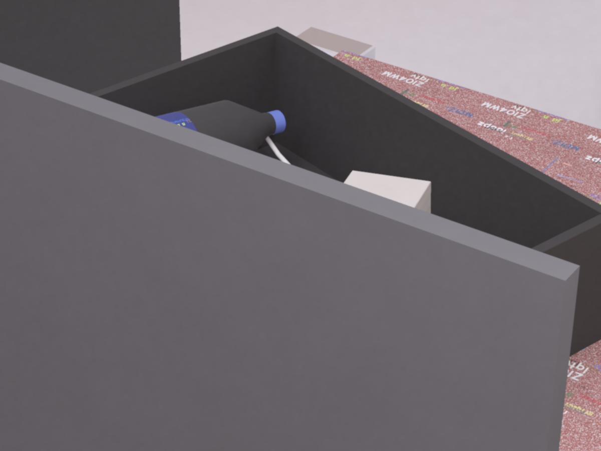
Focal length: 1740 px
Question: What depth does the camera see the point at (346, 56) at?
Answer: 261.5 cm

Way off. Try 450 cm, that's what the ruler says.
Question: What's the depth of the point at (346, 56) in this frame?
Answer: 450 cm

